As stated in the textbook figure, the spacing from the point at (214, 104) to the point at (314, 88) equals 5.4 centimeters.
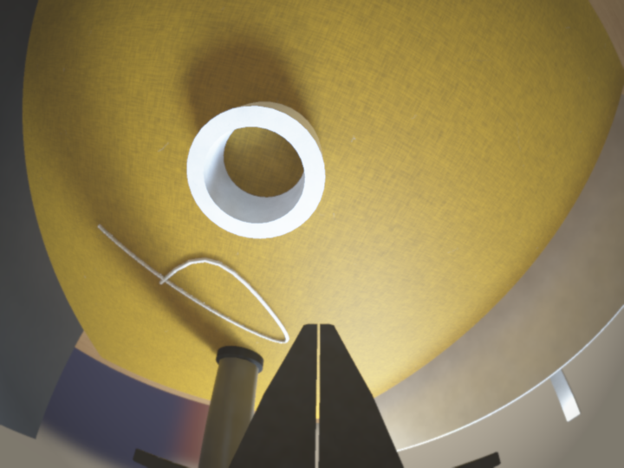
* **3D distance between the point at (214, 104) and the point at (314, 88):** 5.4 centimeters
